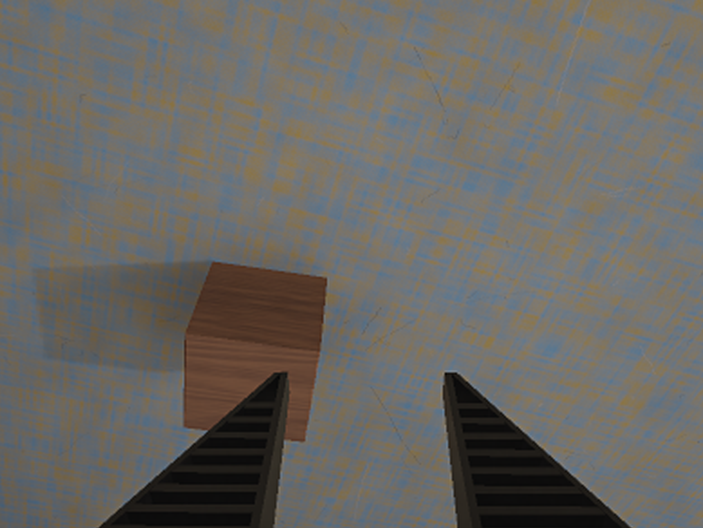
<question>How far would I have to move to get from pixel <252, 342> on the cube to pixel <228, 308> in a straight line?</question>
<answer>20 millimetres</answer>
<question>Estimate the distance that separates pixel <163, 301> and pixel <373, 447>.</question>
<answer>124 millimetres</answer>
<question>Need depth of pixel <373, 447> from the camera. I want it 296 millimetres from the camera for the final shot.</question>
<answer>309 millimetres</answer>
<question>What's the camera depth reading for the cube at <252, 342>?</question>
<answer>215 millimetres</answer>
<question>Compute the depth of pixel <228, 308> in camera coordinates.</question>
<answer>228 millimetres</answer>
